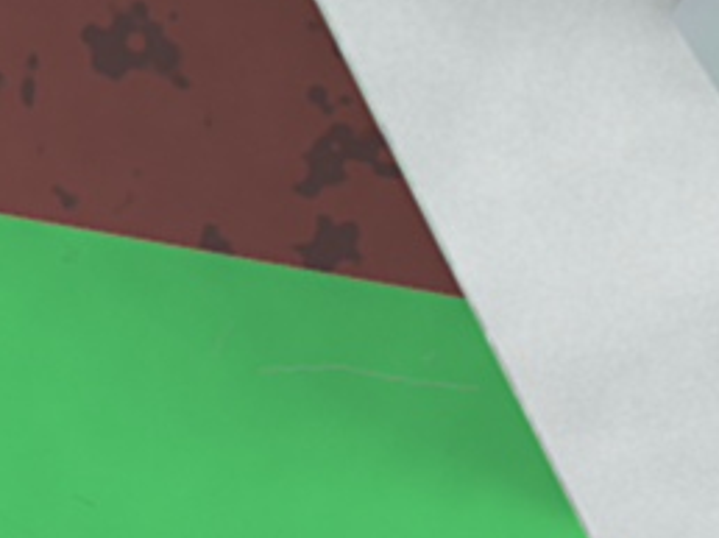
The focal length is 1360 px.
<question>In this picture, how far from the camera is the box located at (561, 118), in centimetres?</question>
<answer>15.7 centimetres</answer>
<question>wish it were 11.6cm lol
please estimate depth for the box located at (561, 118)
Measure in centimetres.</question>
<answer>15.7 centimetres</answer>
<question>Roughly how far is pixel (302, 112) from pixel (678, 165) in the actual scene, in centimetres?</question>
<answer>5.9 centimetres</answer>
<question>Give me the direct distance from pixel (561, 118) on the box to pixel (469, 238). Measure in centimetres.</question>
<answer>1.9 centimetres</answer>
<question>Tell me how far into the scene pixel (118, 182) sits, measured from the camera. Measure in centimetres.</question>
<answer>20 centimetres</answer>
